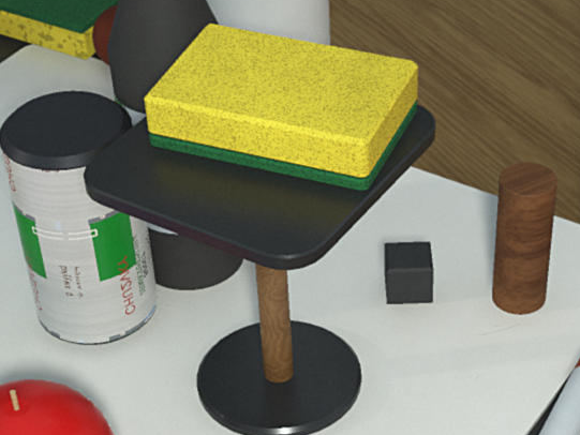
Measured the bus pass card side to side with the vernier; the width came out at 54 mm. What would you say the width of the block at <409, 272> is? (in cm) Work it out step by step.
Depth ≈ 78.9 cm
Endpoints: (385, 272), (433, 272)
Apparent size = 433 - 385 = 48 px
Focal length ≈ 1470 px
Physical size = depth × apparent size / focal length = 78.9 × 48 / 1470 = 2.6 cm
